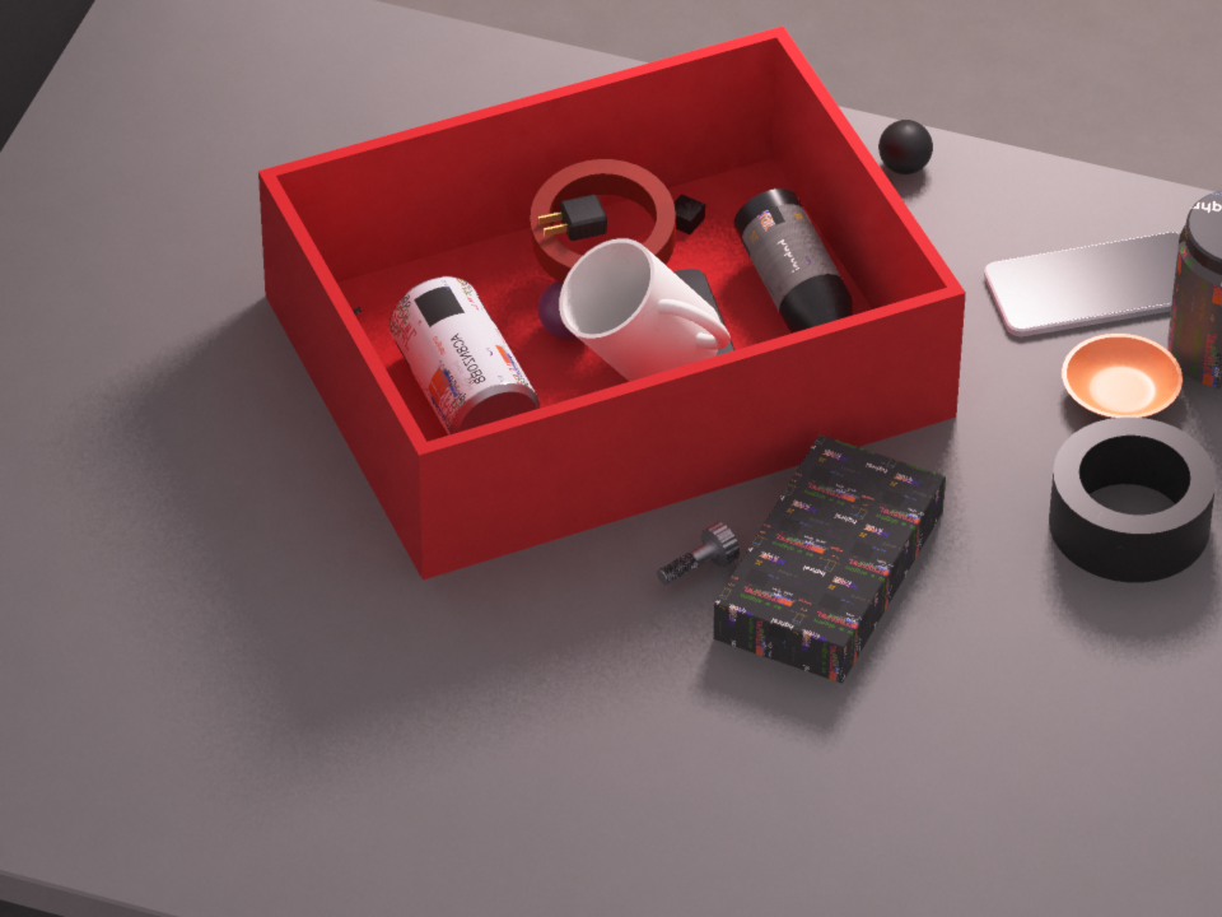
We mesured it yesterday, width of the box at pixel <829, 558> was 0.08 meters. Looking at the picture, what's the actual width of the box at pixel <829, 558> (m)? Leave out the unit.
0.08
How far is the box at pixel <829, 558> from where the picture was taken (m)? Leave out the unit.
2.81
